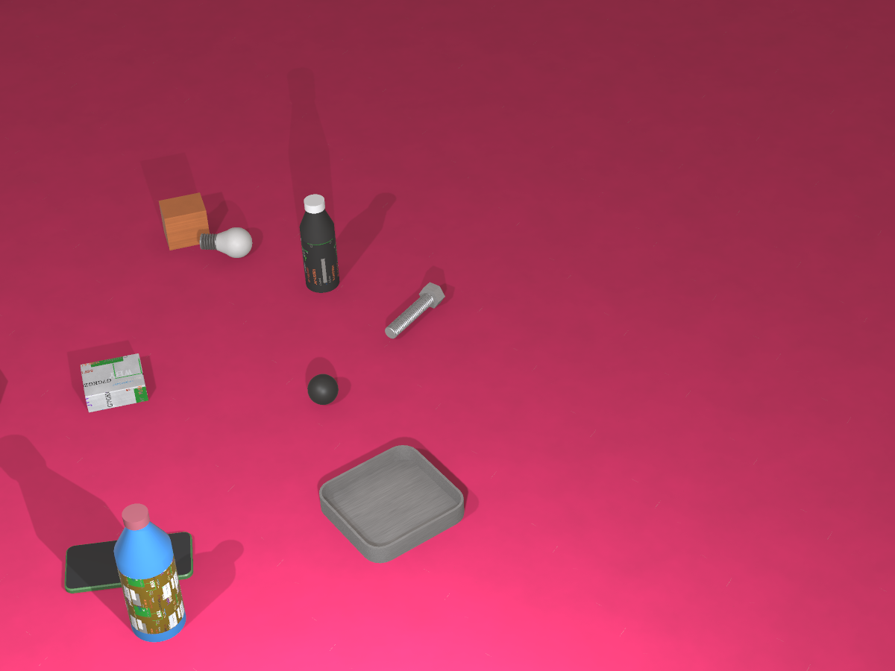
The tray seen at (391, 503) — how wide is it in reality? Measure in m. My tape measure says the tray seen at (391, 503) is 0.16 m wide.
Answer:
0.16 m
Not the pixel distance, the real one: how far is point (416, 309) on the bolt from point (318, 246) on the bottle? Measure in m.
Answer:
about 0.17 m
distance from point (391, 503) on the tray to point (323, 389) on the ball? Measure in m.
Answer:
about 0.22 m
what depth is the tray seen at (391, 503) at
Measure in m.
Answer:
about 2.21 m
